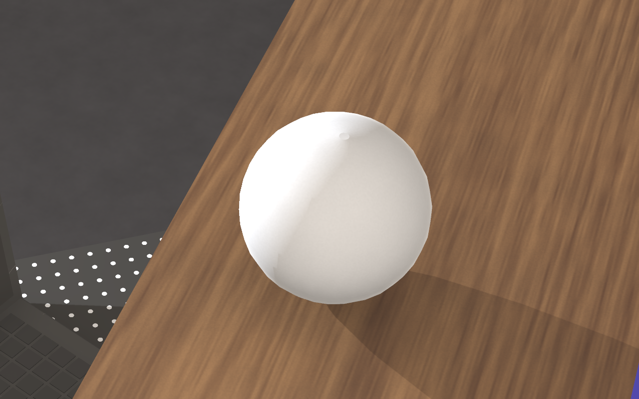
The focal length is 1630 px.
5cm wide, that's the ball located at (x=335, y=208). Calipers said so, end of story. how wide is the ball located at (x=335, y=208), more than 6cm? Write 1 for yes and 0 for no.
0

